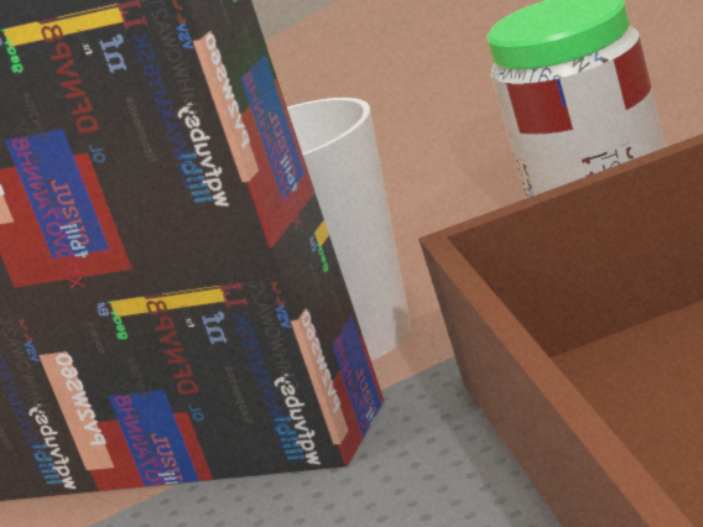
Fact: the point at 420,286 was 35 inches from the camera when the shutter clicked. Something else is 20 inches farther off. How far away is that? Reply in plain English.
That would be 55 inches.
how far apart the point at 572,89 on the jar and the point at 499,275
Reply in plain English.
It comes to 5.1 inches.
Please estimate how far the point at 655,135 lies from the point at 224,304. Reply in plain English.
Straight line: 10.4 inches.
